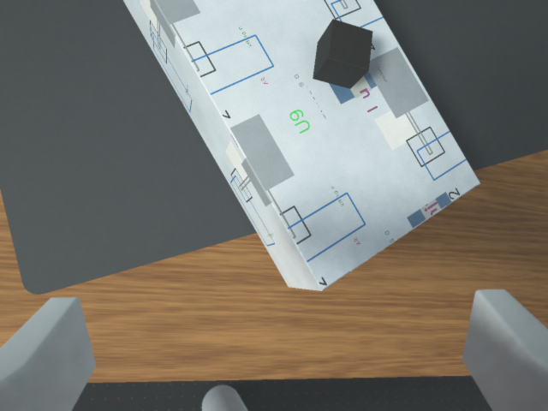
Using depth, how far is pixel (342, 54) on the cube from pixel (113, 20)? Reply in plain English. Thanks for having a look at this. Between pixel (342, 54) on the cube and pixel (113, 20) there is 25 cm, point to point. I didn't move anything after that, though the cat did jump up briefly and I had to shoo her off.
A straight line from pixel (342, 54) on the cube to pixel (113, 20) would be 25 cm long.
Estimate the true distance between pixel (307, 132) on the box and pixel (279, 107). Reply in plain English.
Measured point to point, pixel (307, 132) on the box and pixel (279, 107) are 3 cm apart.
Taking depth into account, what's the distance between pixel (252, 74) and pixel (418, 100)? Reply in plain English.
Going straight from pixel (252, 74) to pixel (418, 100) covers 16 cm.
